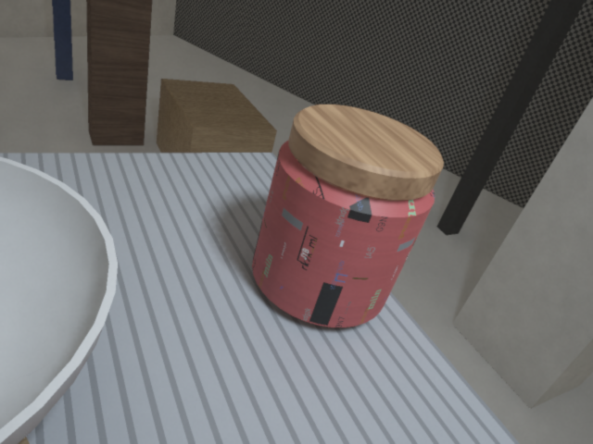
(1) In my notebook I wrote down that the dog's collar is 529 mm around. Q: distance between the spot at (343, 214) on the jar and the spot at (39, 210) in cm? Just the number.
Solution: 13.8
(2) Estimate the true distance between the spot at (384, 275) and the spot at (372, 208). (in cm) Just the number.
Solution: 4.3
